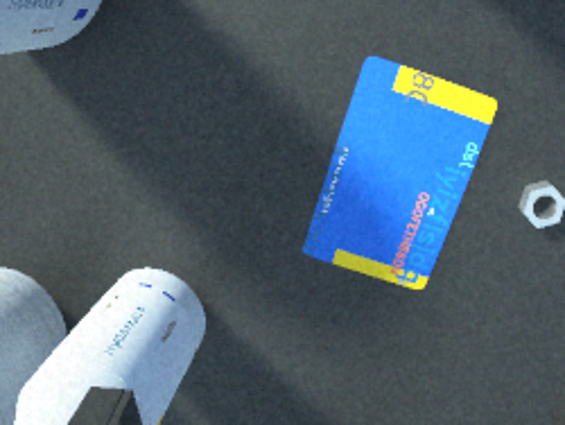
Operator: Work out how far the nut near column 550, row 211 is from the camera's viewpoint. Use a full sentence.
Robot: The depth at the nut near column 550, row 211 is 0.21 meters.
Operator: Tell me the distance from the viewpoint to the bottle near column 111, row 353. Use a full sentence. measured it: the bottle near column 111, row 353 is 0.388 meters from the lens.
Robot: Measured from the camera, the bottle near column 111, row 353 is 0.388 meters away.
